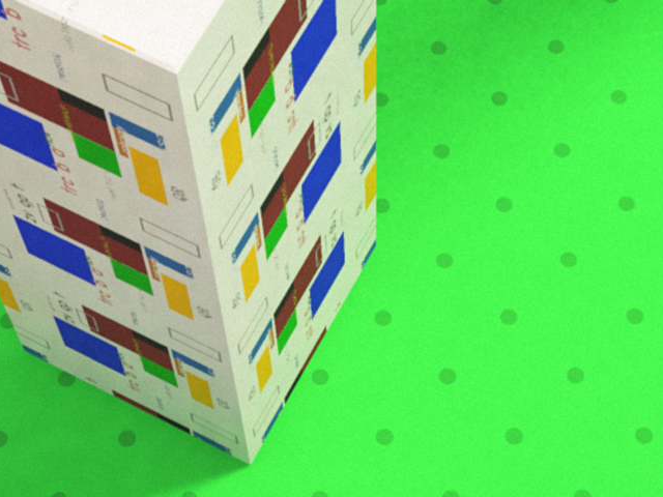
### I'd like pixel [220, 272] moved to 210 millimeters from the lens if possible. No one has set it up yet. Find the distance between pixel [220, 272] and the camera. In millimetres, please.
398

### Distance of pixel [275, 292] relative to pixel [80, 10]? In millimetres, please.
140

